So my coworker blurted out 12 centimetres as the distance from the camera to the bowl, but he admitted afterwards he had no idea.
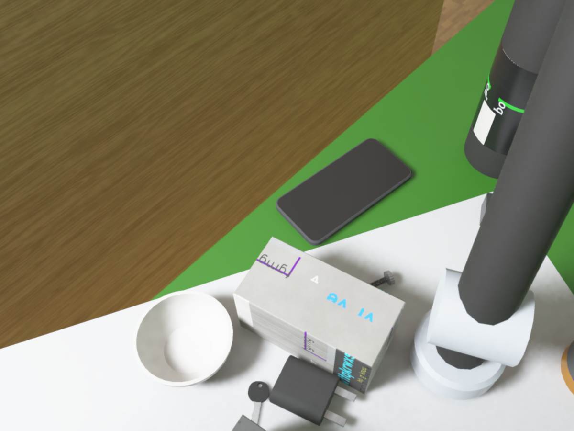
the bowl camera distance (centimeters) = 54.2
